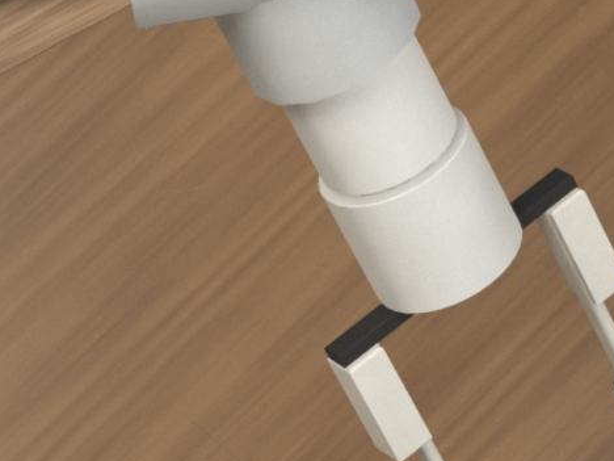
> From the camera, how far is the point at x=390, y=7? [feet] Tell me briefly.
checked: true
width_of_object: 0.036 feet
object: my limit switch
Approximately 4.1 feet.
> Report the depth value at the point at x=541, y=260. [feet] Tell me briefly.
5.2 feet from the camera.
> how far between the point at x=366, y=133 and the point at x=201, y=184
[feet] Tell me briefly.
The distance is about 1.1 feet.
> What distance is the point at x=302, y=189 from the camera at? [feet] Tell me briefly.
That's 5.2 feet.
